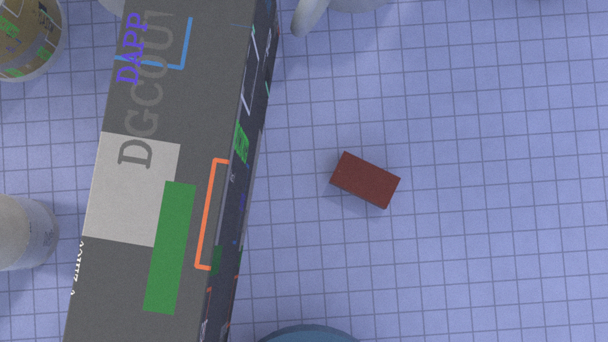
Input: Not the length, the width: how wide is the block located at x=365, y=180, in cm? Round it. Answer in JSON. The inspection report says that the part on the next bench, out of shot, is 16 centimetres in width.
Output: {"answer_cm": 2}
